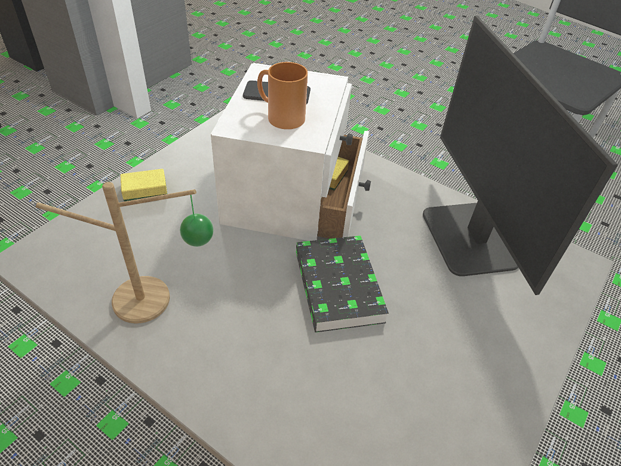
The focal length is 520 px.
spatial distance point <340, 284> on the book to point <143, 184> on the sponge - 55.4 centimetres
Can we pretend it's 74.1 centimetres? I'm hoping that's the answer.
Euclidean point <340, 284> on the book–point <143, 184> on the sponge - 55.4 centimetres
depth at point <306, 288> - 109.9 centimetres
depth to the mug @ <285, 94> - 103.5 centimetres
